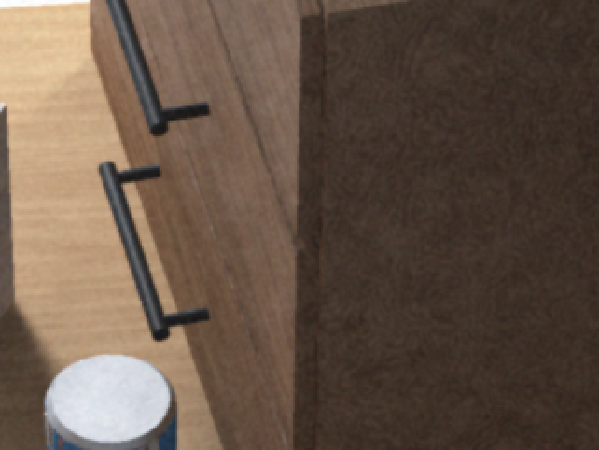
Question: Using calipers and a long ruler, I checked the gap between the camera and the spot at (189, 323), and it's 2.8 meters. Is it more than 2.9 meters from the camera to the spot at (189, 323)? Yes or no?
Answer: No.

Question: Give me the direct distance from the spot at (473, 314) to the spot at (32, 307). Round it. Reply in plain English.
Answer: A straight line from the spot at (473, 314) to the spot at (32, 307) would be 0.4 meters long.

